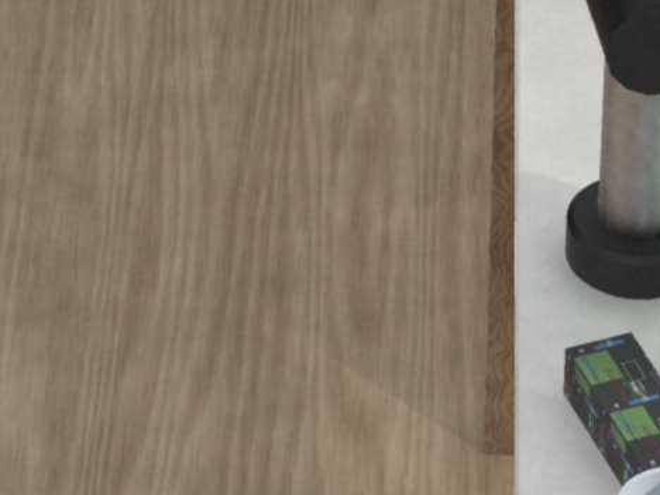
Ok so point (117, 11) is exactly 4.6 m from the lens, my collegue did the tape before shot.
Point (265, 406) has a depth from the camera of 4.19 m.
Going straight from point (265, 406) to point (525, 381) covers 1.04 m.
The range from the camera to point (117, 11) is 4.6 m.
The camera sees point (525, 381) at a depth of 3.16 m.
